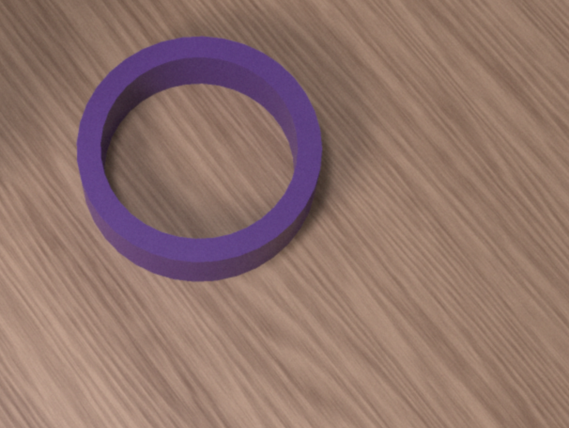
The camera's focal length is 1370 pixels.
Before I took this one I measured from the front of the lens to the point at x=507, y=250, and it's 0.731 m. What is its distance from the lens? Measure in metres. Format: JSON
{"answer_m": 0.731}
